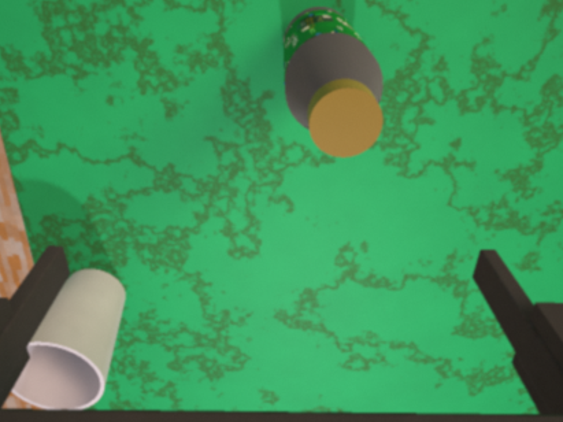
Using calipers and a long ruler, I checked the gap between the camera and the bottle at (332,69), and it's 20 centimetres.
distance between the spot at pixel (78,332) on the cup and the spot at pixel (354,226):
24 centimetres.
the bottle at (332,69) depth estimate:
20 centimetres.
